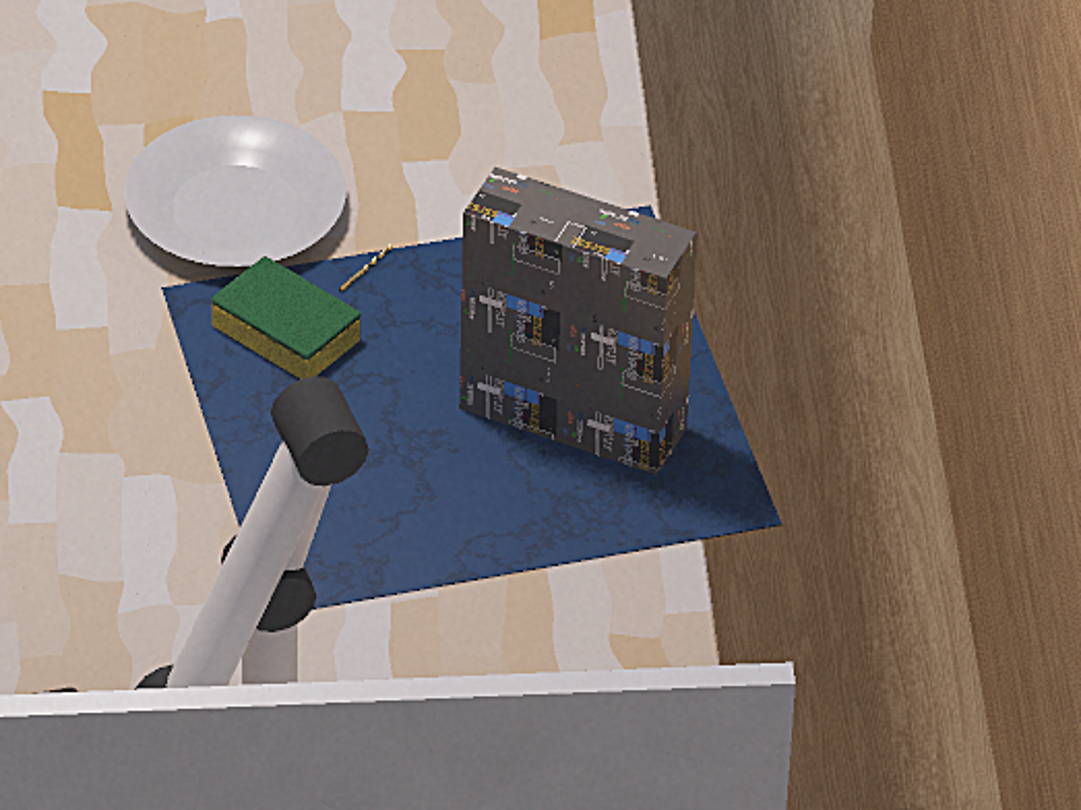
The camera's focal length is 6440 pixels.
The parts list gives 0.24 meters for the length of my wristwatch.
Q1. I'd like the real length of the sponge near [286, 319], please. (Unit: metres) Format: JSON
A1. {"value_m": 0.11}

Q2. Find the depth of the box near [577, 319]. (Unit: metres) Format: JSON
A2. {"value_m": 5}

